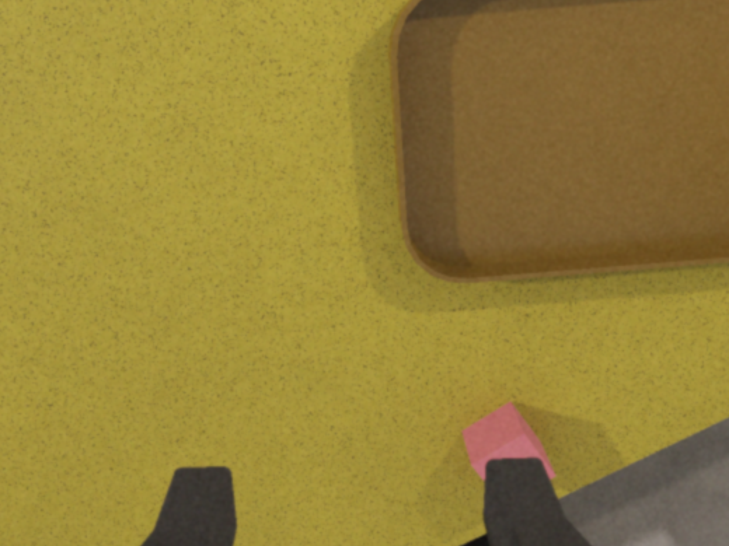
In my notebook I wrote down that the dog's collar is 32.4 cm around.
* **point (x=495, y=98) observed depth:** 38.3 cm
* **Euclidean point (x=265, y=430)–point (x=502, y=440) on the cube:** 14.7 cm
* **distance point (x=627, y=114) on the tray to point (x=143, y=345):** 30.8 cm
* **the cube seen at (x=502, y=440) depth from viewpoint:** 42.4 cm
